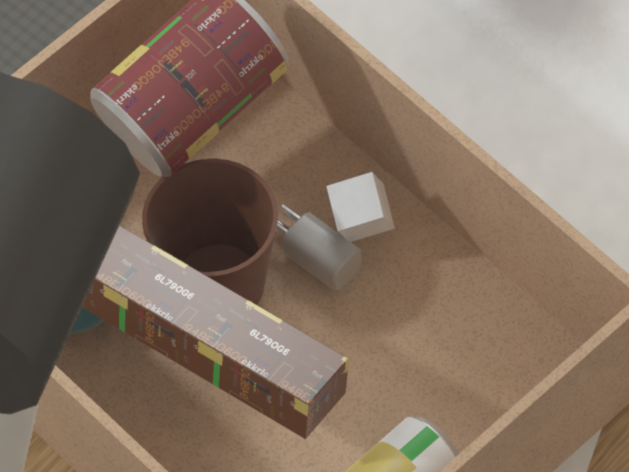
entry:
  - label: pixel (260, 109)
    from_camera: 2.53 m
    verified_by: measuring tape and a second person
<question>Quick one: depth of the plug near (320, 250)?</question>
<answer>2.44 m</answer>
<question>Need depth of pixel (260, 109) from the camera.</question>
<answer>2.53 m</answer>
